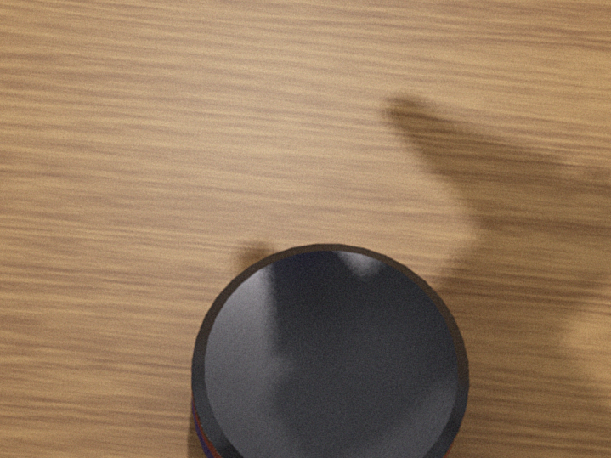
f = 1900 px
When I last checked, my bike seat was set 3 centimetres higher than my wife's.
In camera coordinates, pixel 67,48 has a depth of 65 centimetres.
